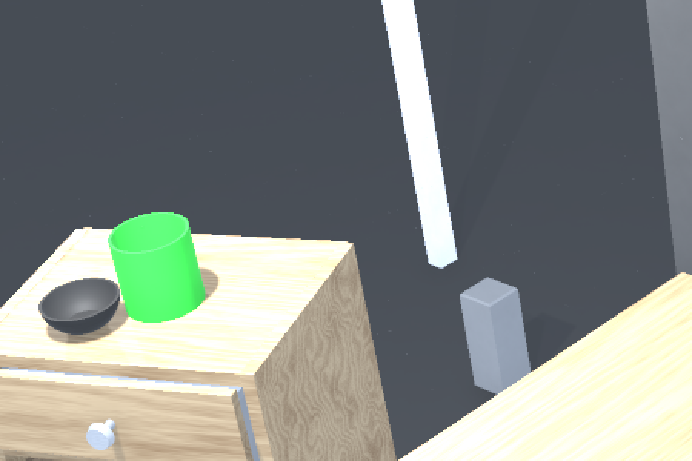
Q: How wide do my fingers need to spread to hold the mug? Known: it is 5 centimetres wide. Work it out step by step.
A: Actual size = 5.0 cm (as stated)
No estimate is needed, so the answer is 5.0 cm.
